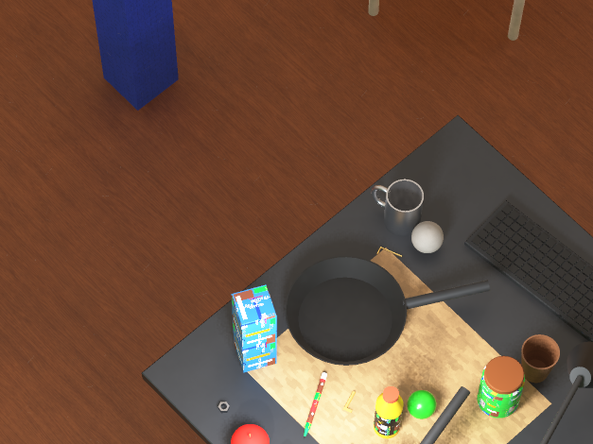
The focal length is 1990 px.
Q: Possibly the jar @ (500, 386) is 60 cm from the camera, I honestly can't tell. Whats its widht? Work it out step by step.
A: Depth ≈ 376.9 cm
Opposite edges: (481, 381), (521, 392)
Apparent size = √((521 − 481)² + (392 − 381)²) = 41 px
Actual size = depth × apparent size ÷ focal length = 376.9 × 41 ÷ 1990 = 7.8 cm
